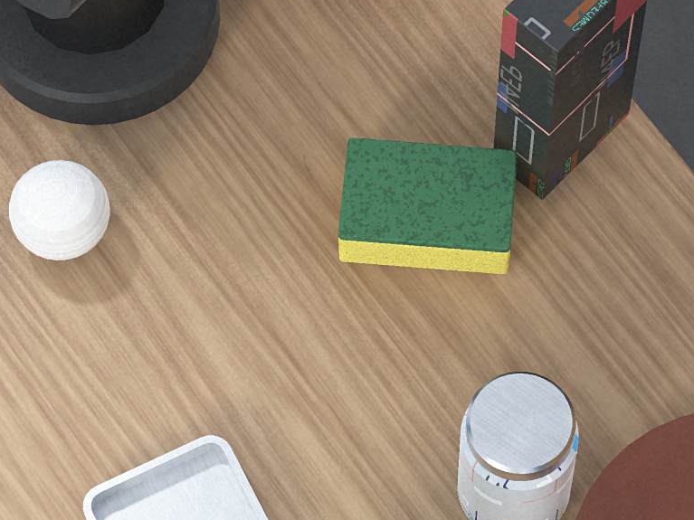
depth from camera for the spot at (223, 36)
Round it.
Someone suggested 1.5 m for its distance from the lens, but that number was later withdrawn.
approx. 1.7 m

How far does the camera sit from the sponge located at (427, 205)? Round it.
approx. 1.6 m

